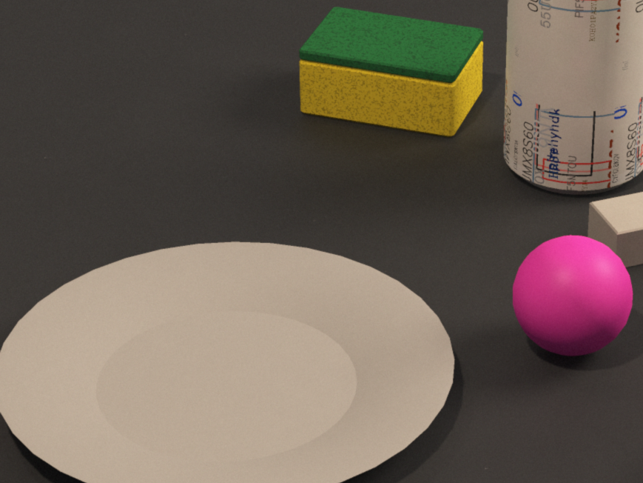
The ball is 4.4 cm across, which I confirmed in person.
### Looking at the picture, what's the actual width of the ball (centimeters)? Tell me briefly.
The stated value is 4.4 cm.

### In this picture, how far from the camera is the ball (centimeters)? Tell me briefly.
Depth: 85.8 cm.

